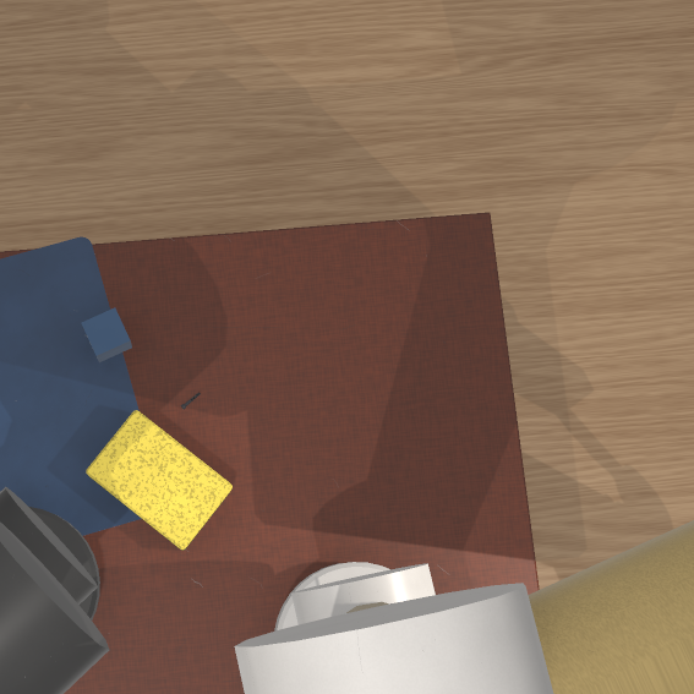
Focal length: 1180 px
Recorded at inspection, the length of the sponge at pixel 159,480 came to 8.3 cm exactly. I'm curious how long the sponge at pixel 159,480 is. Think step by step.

Real size = 8.3 cm (as stated)
No estimate is needed, so the answer is 8.3 cm.
